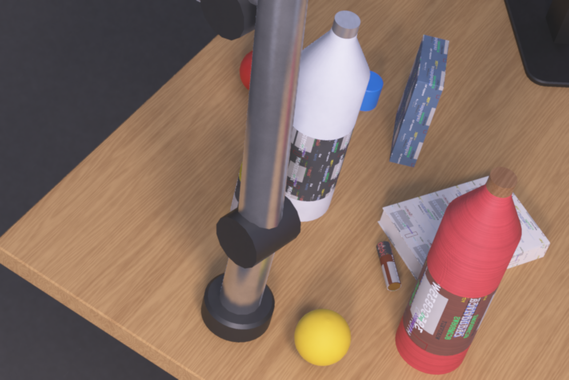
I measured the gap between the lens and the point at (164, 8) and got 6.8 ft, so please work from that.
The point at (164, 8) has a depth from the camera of 6.8 ft.
